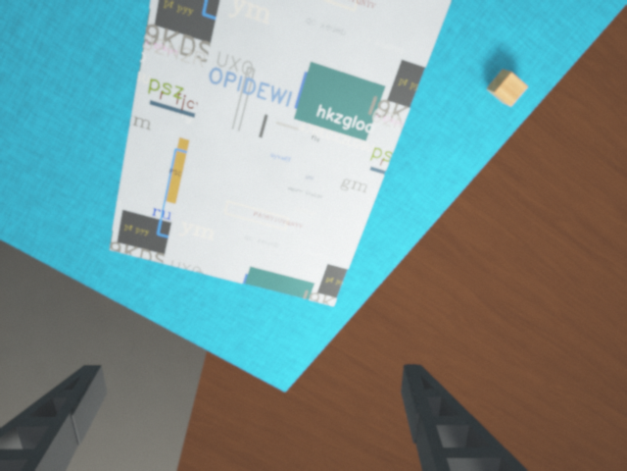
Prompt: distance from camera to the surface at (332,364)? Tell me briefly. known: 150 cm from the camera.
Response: 150 cm, going by the figure you gave.

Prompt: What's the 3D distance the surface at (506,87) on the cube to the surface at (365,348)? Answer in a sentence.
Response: I get 119.2 cm.

